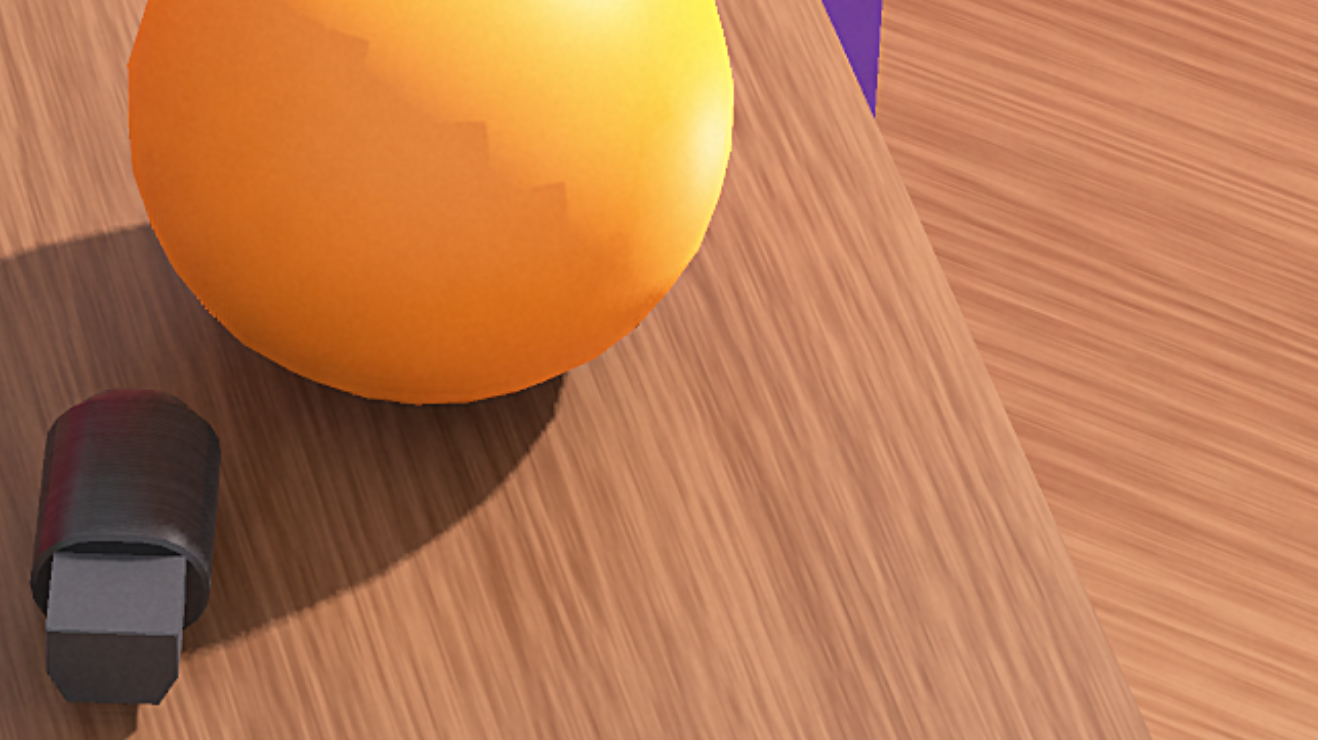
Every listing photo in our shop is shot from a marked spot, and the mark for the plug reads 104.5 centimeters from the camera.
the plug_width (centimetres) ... 2.3
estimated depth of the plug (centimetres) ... 104.5
